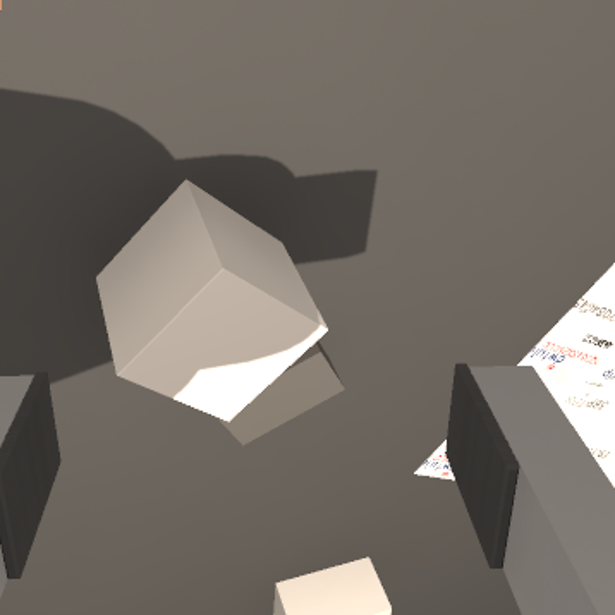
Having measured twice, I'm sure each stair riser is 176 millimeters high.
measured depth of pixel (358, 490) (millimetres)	367
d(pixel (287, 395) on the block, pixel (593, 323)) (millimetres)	151
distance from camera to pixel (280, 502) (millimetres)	351
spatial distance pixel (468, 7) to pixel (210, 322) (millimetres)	115
